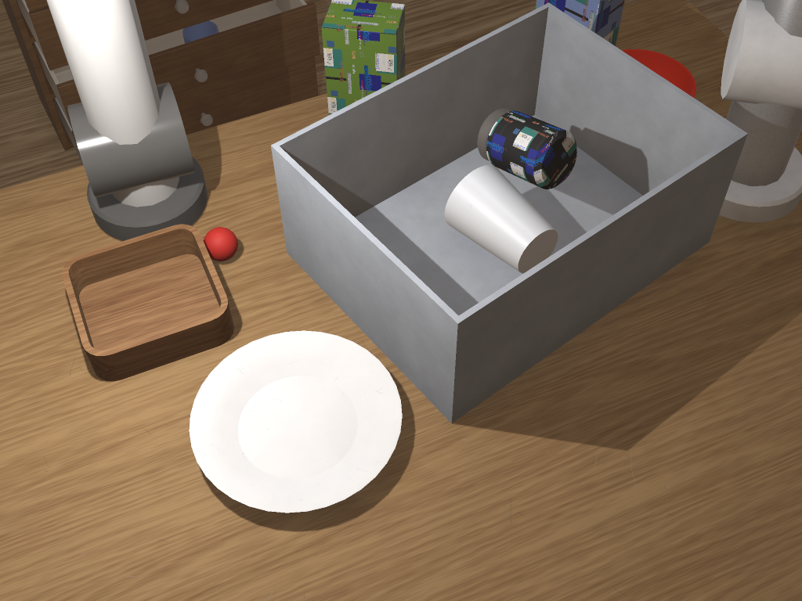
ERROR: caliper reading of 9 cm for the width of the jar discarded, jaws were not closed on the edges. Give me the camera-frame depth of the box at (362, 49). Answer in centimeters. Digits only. 118.7
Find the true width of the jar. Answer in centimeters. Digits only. 6.7
